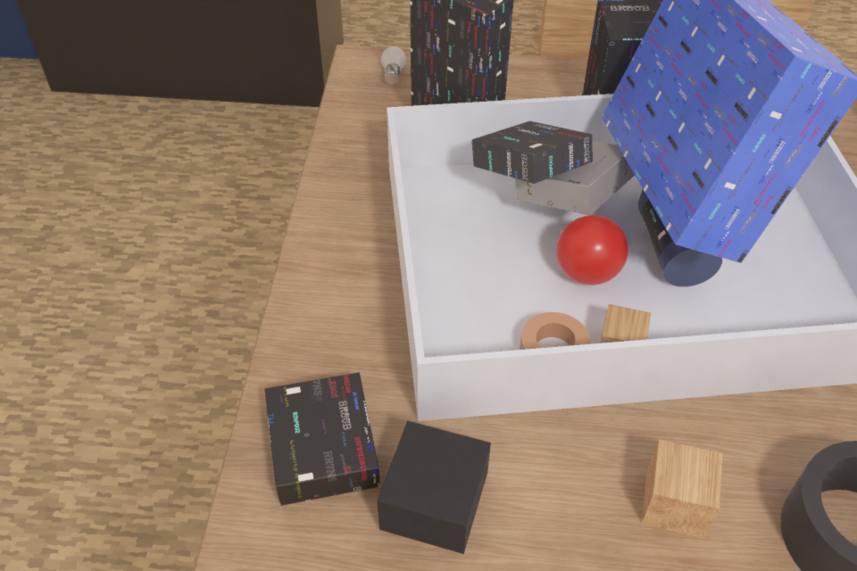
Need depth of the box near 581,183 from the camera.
75.9 cm.

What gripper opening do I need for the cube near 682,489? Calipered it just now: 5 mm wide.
Roughly 5 cm. The 5 mm figure must have the wrong number or unit.

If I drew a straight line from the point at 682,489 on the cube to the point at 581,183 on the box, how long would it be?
27.4 cm.

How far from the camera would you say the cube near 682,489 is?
61.2 cm.

